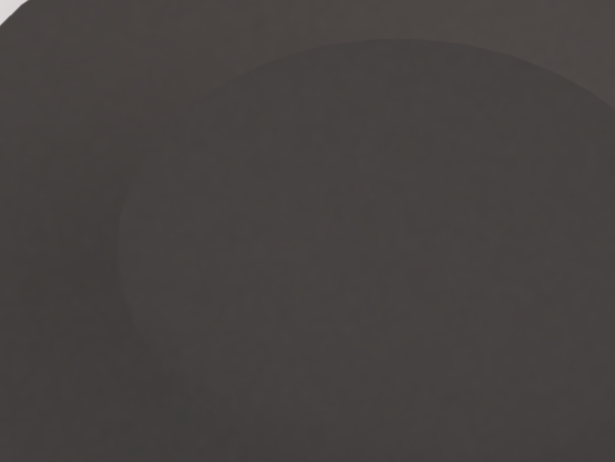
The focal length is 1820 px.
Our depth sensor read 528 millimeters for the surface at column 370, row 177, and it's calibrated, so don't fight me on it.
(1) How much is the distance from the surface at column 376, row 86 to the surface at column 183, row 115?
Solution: 59 millimeters
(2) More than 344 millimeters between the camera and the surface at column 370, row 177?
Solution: Yes
